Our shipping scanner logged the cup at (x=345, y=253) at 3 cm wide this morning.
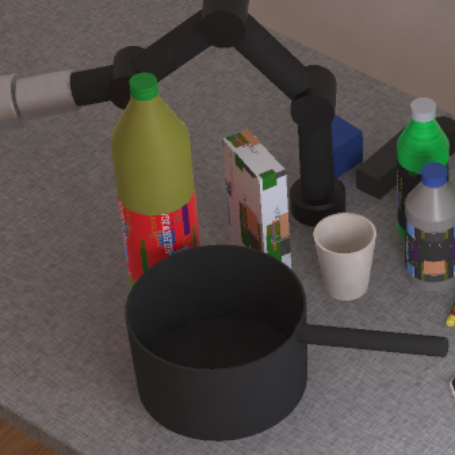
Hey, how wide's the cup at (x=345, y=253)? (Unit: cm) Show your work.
Physical size: about 3.0 cm (from the question)
There's nothing to calculate: the width is 3.0 cm.
